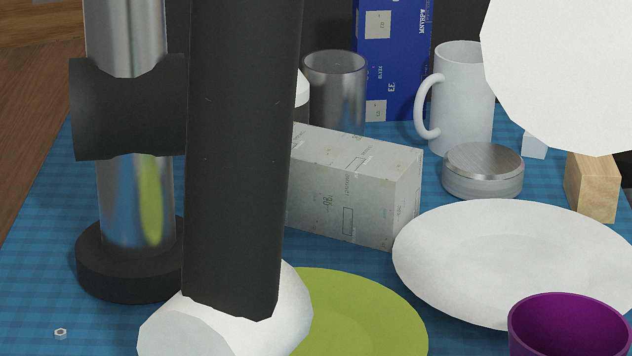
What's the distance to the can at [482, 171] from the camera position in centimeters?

about 115.7 centimetres

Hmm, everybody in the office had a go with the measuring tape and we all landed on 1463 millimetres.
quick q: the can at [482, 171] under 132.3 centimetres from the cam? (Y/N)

N

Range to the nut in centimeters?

about 120 centimetres

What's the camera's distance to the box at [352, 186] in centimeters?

about 134.9 centimetres

